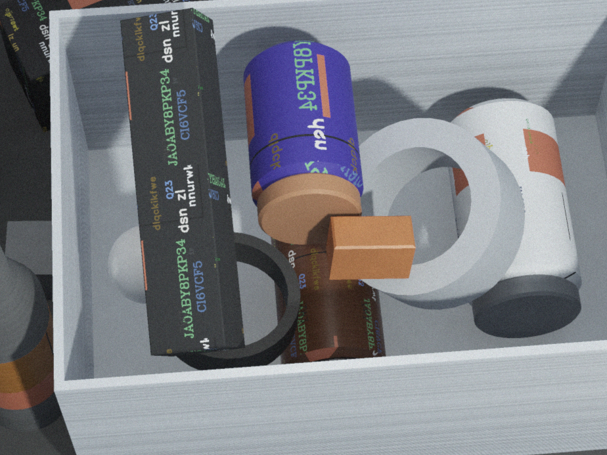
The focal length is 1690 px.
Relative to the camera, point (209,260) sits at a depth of 982 mm.
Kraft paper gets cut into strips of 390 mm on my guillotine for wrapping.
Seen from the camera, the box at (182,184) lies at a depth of 991 mm.
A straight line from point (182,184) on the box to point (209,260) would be 48 mm long.
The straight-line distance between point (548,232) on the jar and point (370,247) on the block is 152 mm.
